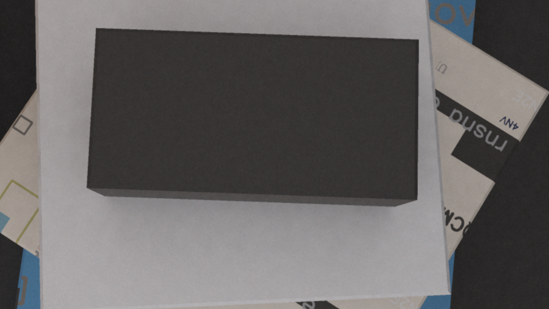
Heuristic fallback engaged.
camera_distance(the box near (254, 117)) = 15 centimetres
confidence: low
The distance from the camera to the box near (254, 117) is 16.8 centimetres.
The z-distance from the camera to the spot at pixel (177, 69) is 16.8 centimetres.
